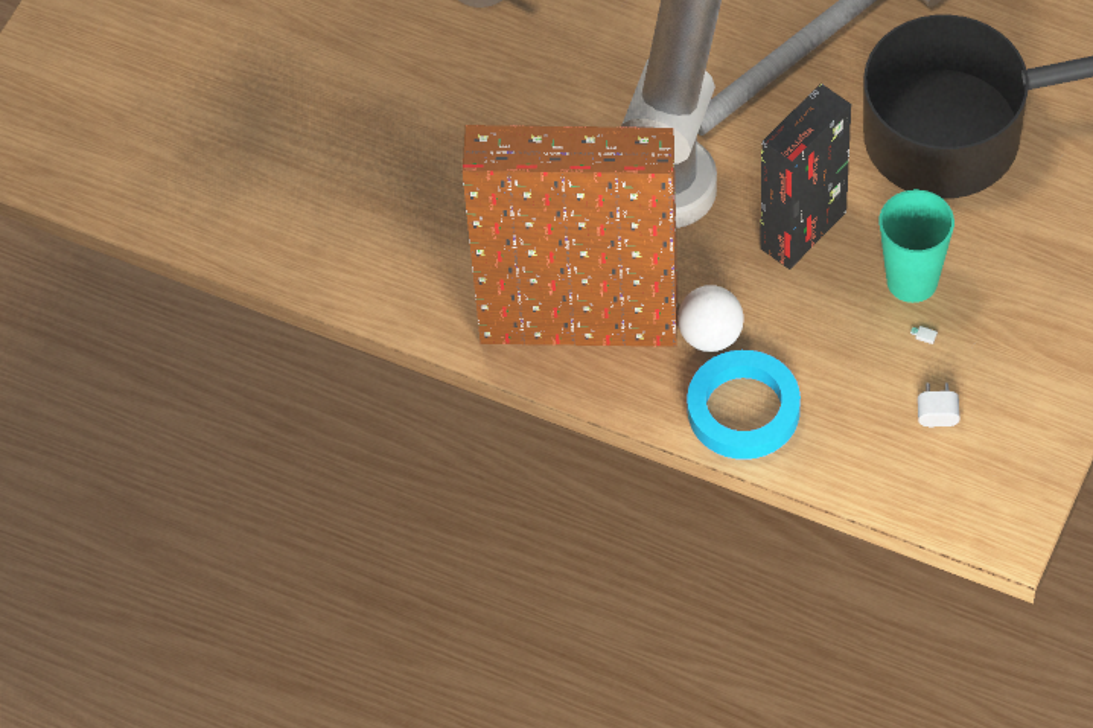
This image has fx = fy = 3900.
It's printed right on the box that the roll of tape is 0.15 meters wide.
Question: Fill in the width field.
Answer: You said it's 0.15 meters.

